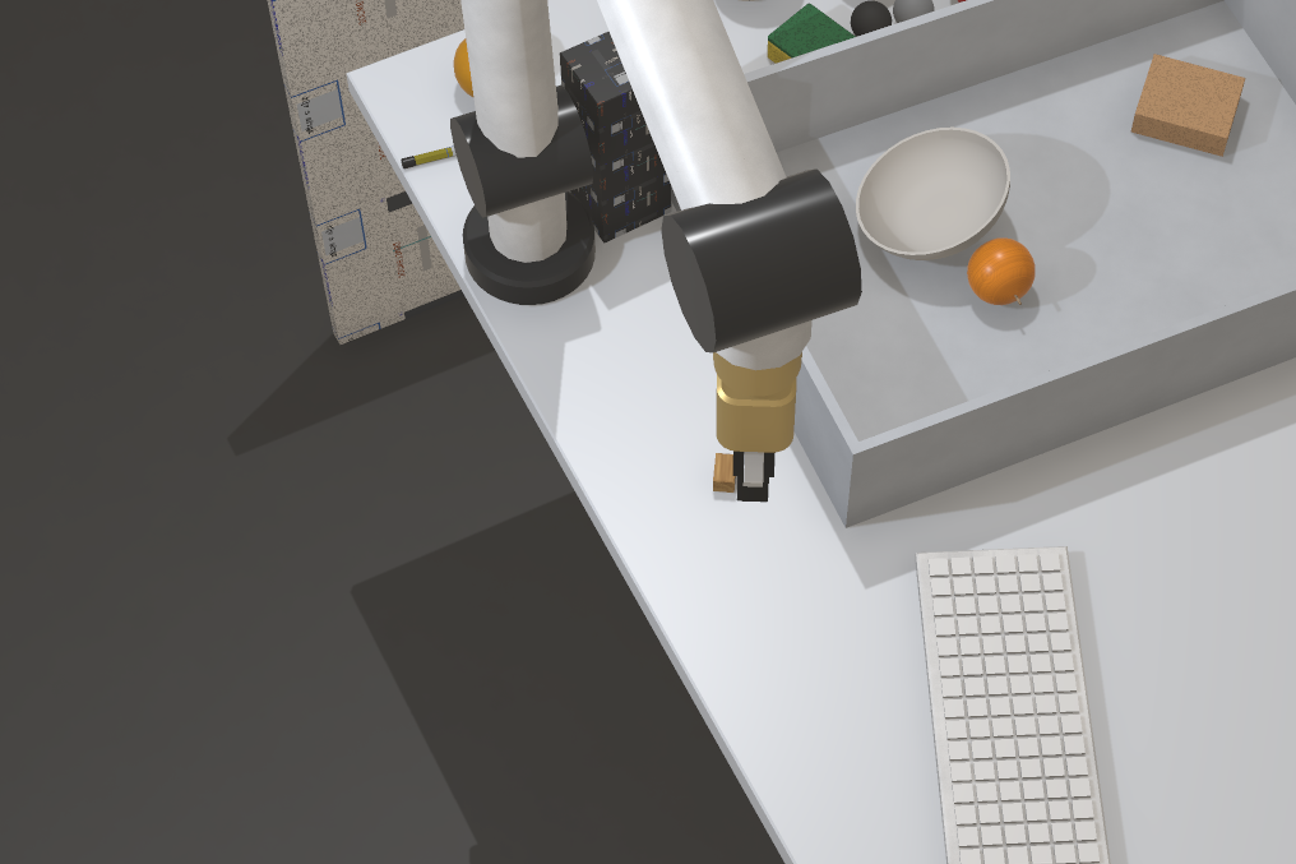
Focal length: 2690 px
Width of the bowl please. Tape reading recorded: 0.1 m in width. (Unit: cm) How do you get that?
Real span = 10.0 cm (as stated)
There's nothing to calculate: the width is 10.0 cm.
